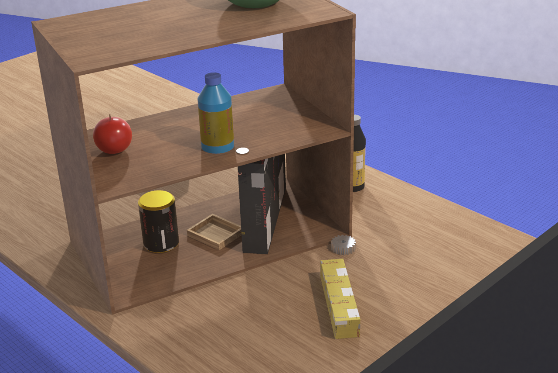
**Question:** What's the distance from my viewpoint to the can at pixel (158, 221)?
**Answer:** approximately 1.73 meters

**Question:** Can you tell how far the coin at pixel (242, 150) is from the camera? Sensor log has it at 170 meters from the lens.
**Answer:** That 170 meters doesn't fit this picture. I'd estimate 1.64 meters.

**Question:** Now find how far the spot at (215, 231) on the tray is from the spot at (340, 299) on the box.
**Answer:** approximately 0.38 meters

